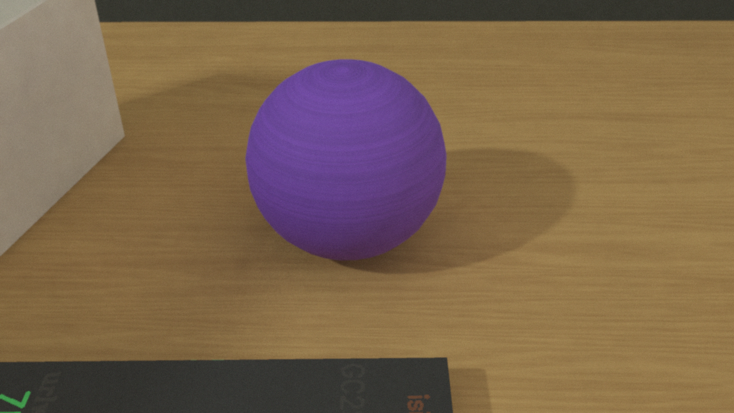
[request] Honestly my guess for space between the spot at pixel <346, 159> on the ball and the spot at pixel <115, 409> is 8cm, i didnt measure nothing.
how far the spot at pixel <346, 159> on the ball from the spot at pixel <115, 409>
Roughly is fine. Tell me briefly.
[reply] roughly 9cm
